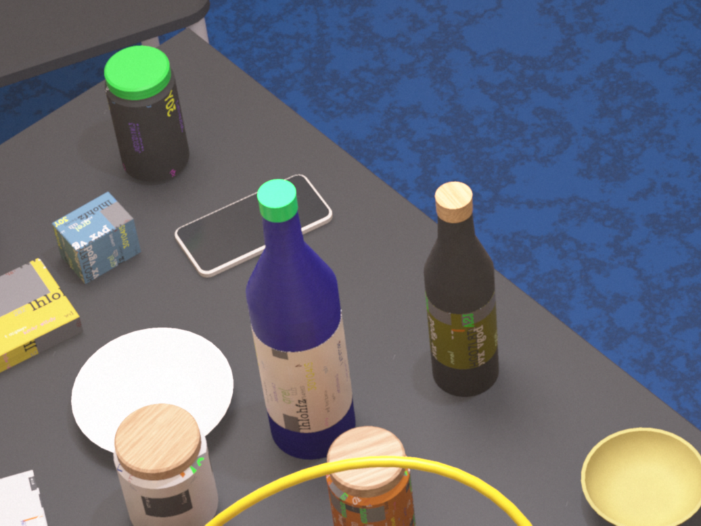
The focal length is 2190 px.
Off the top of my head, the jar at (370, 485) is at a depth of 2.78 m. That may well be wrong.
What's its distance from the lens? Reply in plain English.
The jar at (370, 485) has a depth from the camera of 1.74 m.

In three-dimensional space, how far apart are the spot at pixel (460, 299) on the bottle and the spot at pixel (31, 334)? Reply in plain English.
As the crow flies, the spot at pixel (460, 299) on the bottle to the spot at pixel (31, 334) is 0.42 m.

